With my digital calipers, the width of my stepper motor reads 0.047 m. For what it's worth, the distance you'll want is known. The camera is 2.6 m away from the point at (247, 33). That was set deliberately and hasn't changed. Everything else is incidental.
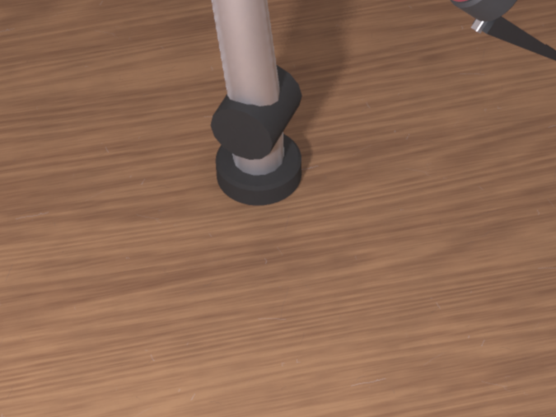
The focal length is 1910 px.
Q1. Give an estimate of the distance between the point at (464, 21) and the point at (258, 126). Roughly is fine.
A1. 0.5 m

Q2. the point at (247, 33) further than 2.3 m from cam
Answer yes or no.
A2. yes

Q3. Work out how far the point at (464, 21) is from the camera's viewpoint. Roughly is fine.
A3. 3.1 m

